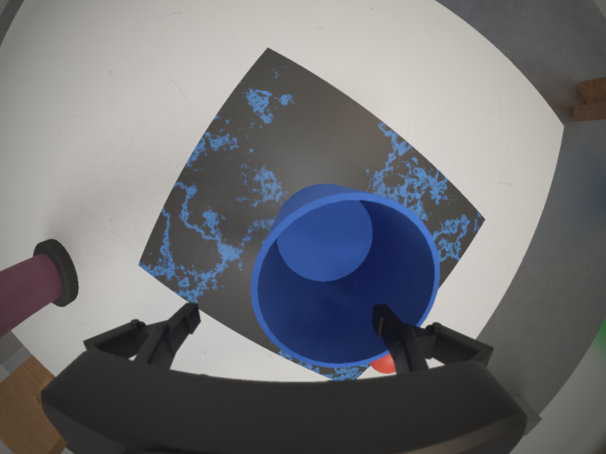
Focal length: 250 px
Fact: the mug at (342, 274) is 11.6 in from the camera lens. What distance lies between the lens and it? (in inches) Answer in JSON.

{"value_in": 11.6}

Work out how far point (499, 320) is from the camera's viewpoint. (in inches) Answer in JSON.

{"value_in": 66.1}

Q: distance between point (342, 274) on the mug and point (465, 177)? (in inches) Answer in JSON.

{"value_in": 8.2}

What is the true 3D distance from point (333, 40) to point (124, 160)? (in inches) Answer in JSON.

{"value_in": 12.1}

